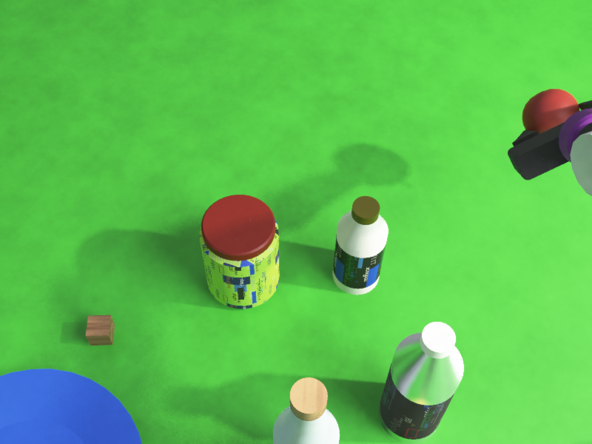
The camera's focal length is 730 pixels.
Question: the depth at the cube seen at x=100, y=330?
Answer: The cube seen at x=100, y=330 is at a depth of 83.7 centimetres.

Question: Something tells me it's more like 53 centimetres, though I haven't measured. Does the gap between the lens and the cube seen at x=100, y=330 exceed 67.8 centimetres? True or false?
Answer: True.

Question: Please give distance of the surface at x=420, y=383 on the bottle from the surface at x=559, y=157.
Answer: Between the surface at x=420, y=383 on the bottle and the surface at x=559, y=157, the distance is 25 centimetres.

